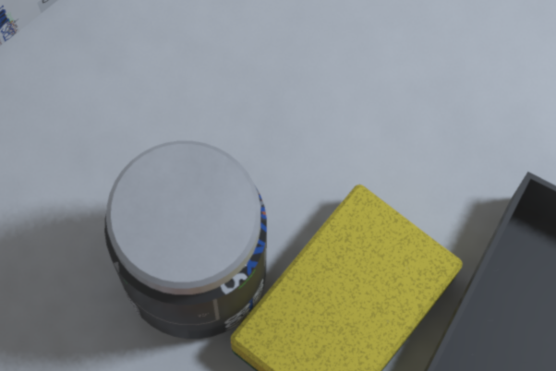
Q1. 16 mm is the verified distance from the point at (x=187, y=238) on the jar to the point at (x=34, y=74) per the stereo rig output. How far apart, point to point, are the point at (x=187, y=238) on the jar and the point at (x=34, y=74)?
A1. About 16 cm, going by the photo. Is 16 mm a typo?

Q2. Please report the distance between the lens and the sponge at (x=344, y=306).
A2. ~59 cm

